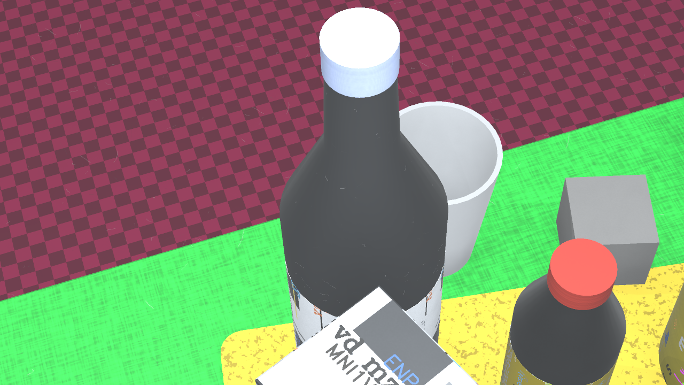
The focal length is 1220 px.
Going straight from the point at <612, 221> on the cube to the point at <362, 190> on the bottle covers 25 centimetres.
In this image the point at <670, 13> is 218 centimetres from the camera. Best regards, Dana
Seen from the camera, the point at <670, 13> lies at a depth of 218 centimetres.
